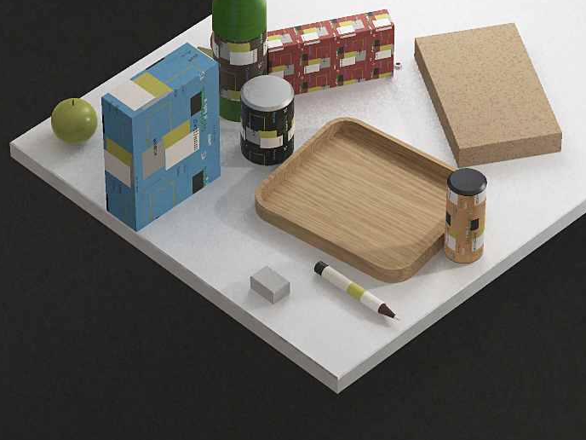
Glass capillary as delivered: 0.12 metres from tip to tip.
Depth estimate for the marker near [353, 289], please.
4.61 metres

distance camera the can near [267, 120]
4.74 metres

